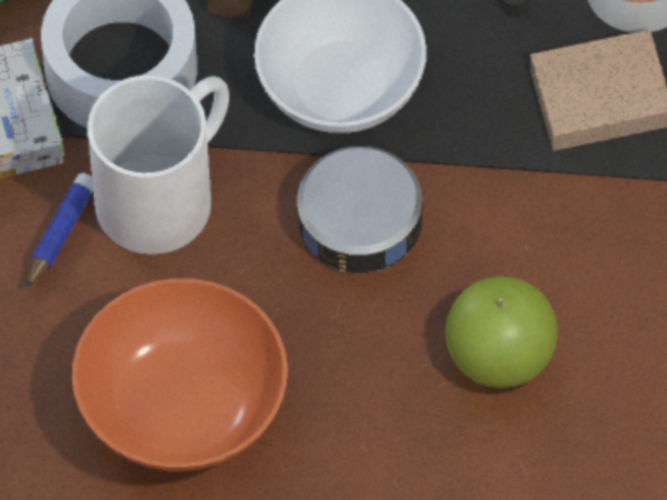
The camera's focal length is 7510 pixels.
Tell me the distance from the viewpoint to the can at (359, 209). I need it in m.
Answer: 5.1 metres
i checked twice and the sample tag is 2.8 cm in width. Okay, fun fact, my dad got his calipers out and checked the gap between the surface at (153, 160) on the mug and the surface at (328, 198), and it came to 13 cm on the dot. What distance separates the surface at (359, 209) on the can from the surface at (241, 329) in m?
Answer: 0.11 metres
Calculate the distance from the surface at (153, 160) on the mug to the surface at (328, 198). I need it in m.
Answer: 0.13 metres
